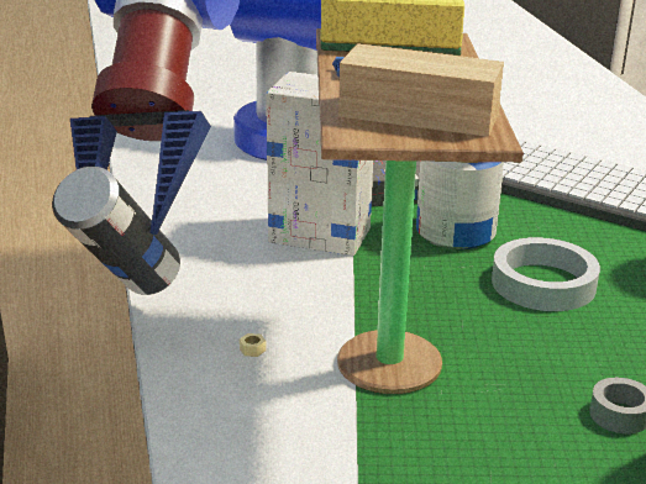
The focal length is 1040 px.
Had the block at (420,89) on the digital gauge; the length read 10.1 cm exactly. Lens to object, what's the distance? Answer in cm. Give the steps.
Real size = 10.1 cm (as stated)
Edges: (340, 80), (500, 99)
Size in the image = sqrt((500 - 340)^2 + (99 - 80)^2) = 161 px
Depth = focal length * real size / size in the image = 1040 * 10.1 / 161 = 65.2 cm
